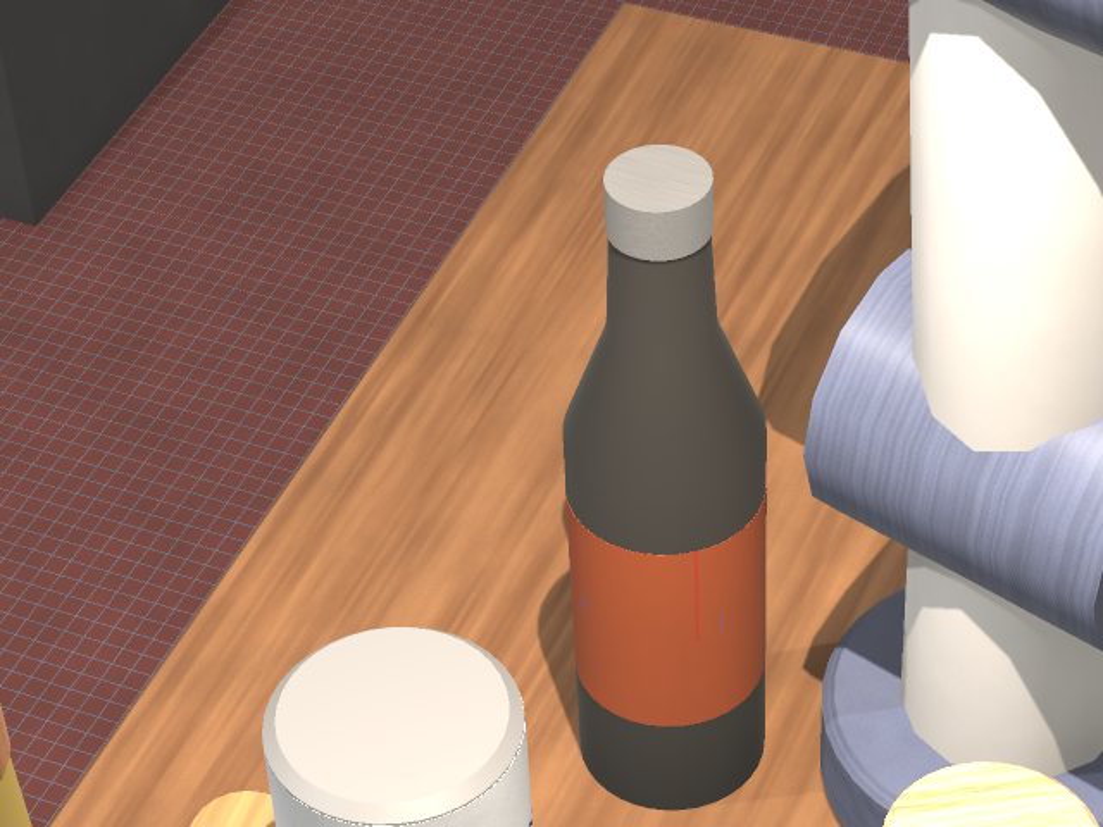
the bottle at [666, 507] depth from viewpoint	0.88 m.
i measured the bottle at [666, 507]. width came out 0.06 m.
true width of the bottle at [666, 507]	0.06 m.
